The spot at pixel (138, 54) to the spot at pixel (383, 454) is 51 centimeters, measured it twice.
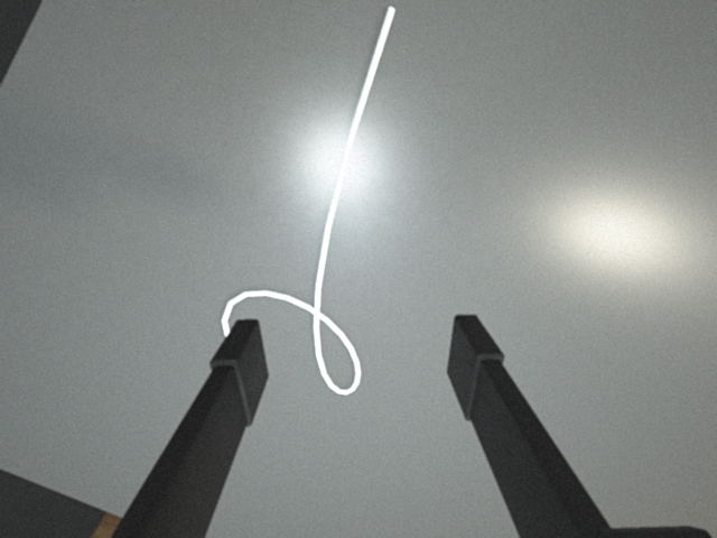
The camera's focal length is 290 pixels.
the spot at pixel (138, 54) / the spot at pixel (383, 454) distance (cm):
51
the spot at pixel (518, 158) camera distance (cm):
26
